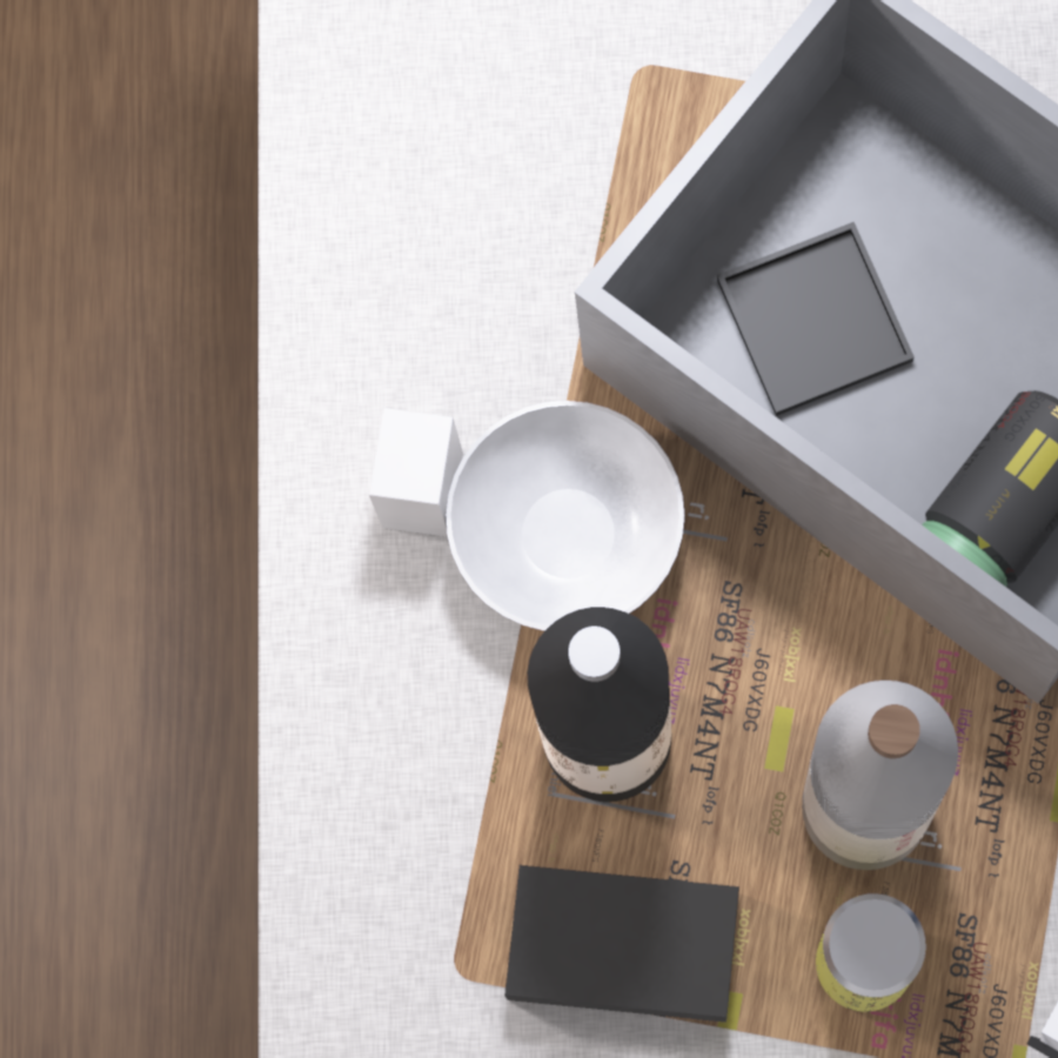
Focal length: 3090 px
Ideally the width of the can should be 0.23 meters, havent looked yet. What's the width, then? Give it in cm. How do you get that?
Distance: about 197.6 cm
Edges: (824, 930), (915, 975)
Size in pixels = sqrt((915 - 824)^2 + (975 - 930)^2) = 102 px
Physical size = distance * size in pixels / focal length = 197.6 * 102 / 3090 = 6.5 cm
